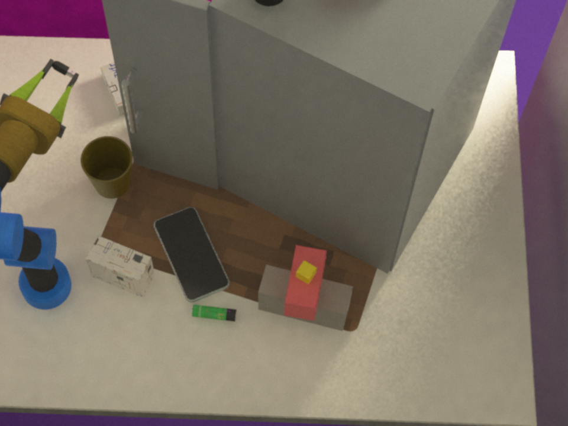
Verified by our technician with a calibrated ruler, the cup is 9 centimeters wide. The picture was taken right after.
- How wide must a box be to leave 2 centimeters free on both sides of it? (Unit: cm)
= 13
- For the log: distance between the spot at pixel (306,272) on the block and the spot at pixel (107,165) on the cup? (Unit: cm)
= 46
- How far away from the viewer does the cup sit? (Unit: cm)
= 217
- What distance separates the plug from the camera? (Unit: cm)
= 207
